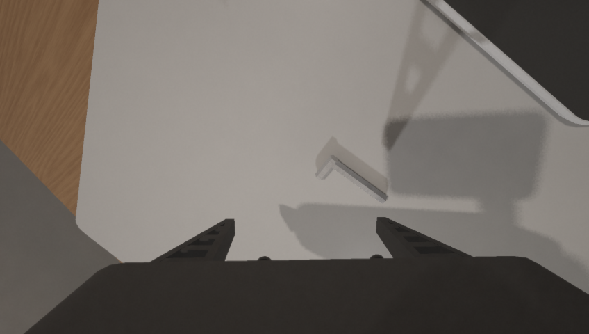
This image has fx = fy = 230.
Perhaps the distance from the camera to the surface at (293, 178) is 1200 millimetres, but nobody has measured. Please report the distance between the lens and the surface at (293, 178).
153 millimetres

